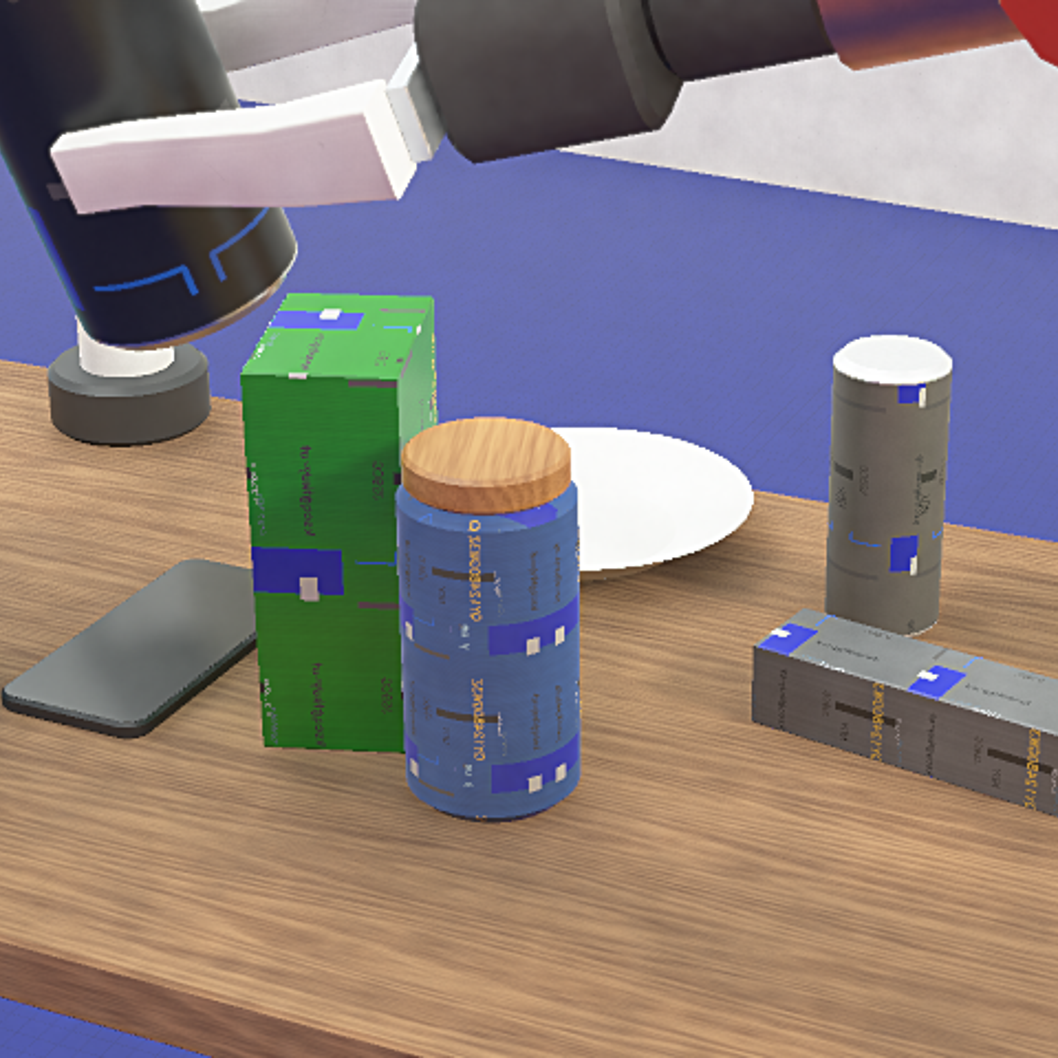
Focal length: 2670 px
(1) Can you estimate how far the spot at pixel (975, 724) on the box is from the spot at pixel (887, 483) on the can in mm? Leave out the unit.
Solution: 143
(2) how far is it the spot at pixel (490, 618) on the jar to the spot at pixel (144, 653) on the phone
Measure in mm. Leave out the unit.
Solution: 233
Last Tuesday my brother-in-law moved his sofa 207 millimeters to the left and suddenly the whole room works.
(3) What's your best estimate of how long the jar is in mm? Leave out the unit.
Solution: 163
